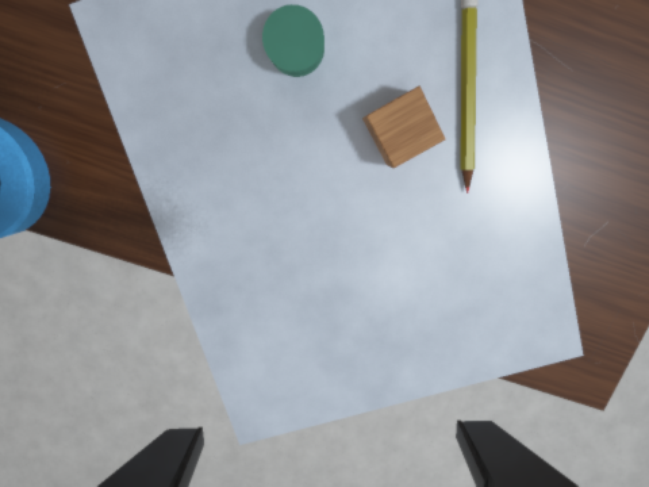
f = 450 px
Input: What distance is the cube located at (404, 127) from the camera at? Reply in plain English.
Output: Measured from the camera, the cube located at (404, 127) is 0.287 m away.
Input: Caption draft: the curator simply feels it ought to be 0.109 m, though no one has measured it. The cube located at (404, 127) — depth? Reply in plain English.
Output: The camera is separated from the cube located at (404, 127) by 0.287 m.
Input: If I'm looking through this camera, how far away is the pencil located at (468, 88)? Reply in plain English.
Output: The pencil located at (468, 88) has a depth from the camera of 0.309 m.
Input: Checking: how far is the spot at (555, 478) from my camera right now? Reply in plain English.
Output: The z-distance from the camera to the spot at (555, 478) is 0.089 m.
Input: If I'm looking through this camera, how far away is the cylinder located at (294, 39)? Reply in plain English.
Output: Relative to the camera, the cylinder located at (294, 39) sits at a depth of 0.287 m.
